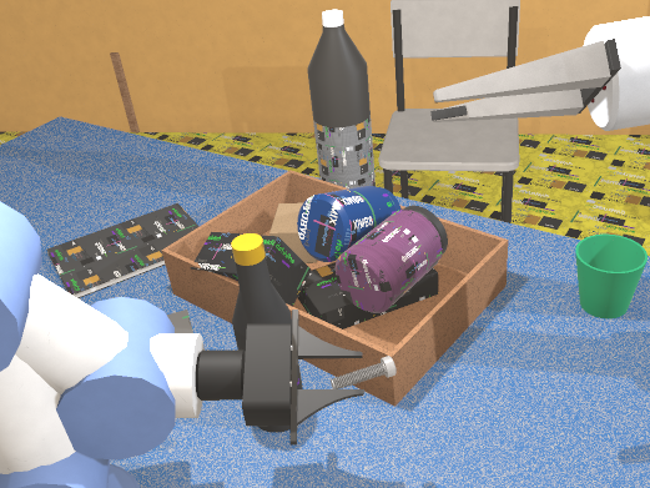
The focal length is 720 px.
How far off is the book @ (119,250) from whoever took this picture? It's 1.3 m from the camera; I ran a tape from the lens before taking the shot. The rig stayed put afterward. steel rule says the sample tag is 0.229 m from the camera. 1.3 m
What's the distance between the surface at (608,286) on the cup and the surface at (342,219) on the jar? 0.385 m
